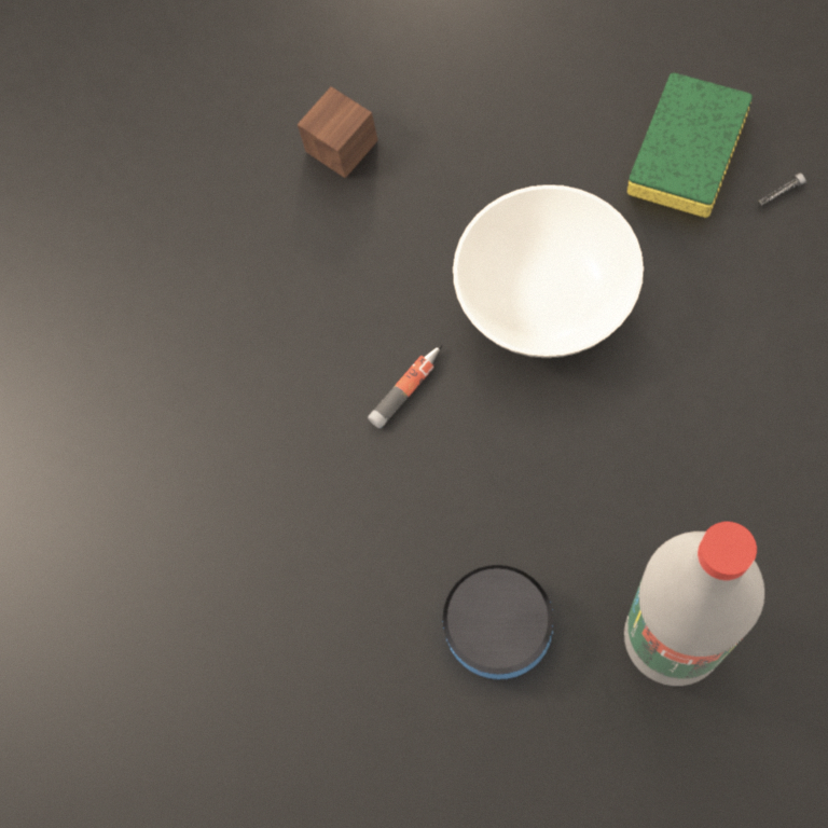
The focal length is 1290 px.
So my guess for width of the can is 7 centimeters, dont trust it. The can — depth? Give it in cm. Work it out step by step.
Real span ≈ 8.3 cm
Edges: (443, 622), (552, 622)
Span in pixels = 552 - 443 = 109 px
Depth = focal length × real span / span in pixels = 1290 × 8.3 / 109 = 98.2 cm
